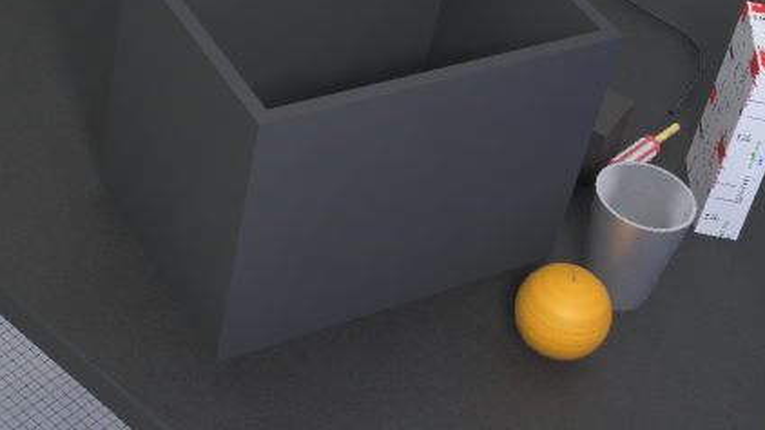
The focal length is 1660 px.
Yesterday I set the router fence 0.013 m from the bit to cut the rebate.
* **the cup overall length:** 0.1 m
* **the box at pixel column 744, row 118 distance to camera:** 1.3 m
